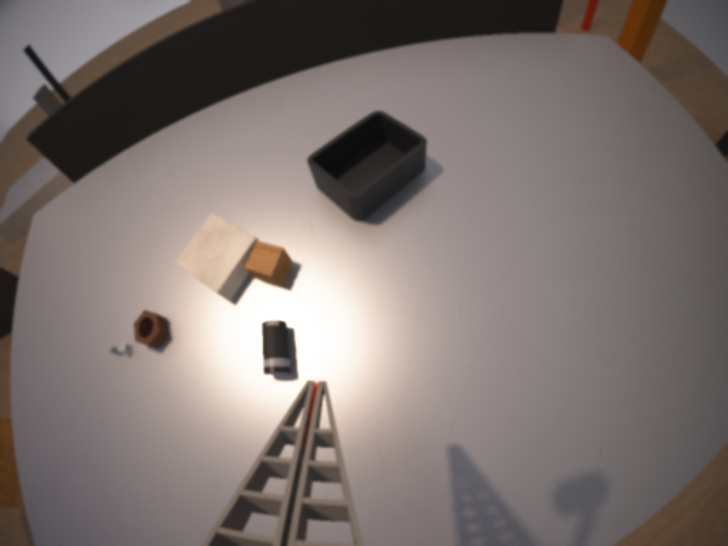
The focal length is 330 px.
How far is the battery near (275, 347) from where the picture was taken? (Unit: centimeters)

28.8

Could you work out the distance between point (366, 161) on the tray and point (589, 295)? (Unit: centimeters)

29.9

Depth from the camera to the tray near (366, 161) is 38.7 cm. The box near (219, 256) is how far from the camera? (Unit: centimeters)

32.8

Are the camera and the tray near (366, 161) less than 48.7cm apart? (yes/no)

Yes

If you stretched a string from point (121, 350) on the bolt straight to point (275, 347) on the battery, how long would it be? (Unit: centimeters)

21.3

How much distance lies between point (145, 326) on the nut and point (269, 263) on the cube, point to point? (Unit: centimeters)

18

